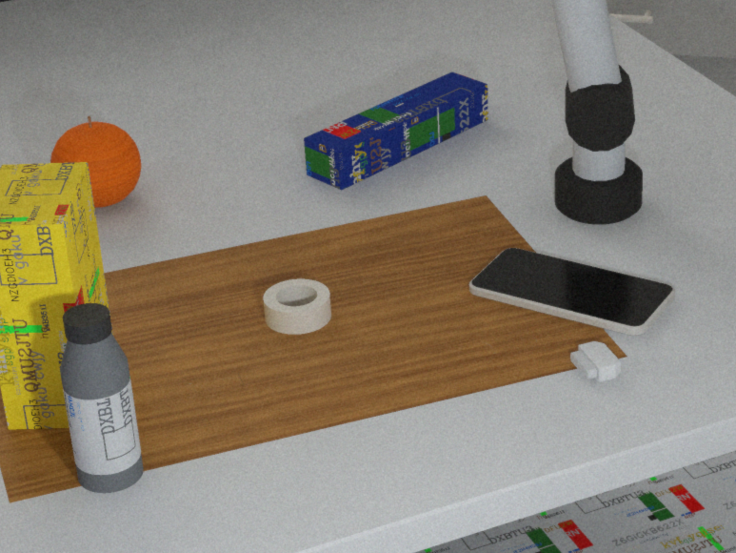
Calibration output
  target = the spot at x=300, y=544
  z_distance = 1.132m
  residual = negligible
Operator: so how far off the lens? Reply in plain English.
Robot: The camera is 1.132m from the spot at x=300, y=544.
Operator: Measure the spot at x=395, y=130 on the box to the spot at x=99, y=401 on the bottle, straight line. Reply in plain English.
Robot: It comes to 0.515m.
